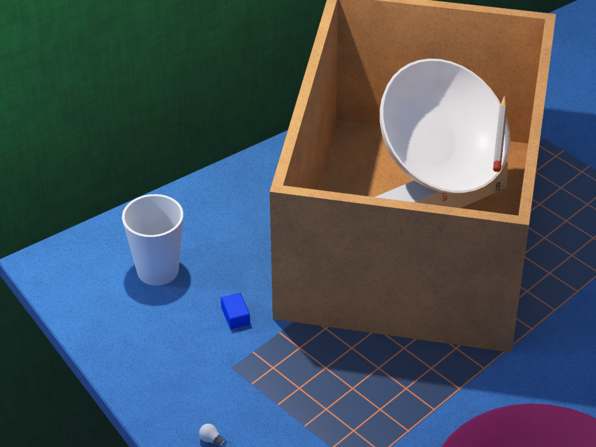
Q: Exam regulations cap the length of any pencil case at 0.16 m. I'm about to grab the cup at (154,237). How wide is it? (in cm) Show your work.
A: Distance ≈ 200.7 cm
Endpoints: (128, 240), (180, 240)
Size in pixels = 180 − 128 = 52 px
Focal length ≈ 1610 px
Physical size = distance × size in pixels / focal length = 200.7 × 52 / 1610 = 6.5 cm
